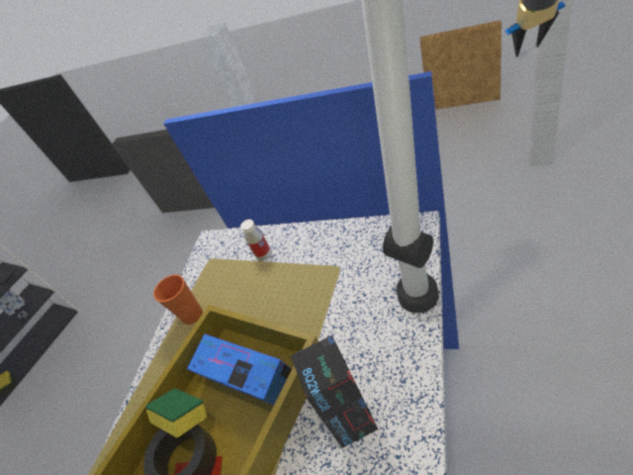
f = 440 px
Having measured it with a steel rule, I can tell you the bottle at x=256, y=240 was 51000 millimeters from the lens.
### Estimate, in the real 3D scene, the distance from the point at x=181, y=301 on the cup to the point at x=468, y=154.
Approximately 1986 millimeters

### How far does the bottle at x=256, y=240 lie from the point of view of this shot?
Roughly 1021 millimeters. The 51000 millimeters figure must have the wrong number or unit.

